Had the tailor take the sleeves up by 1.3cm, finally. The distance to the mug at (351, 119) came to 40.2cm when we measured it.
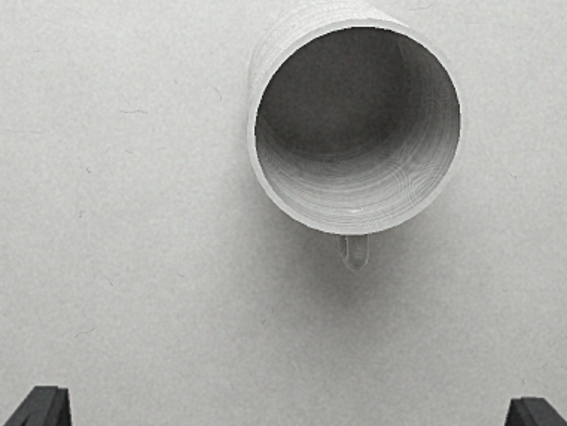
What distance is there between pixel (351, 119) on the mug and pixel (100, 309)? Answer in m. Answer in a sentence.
It comes to 0.198 m.
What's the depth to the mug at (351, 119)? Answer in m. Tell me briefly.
According to the information above, 0.402 m.
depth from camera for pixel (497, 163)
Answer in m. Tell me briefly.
0.42 m.
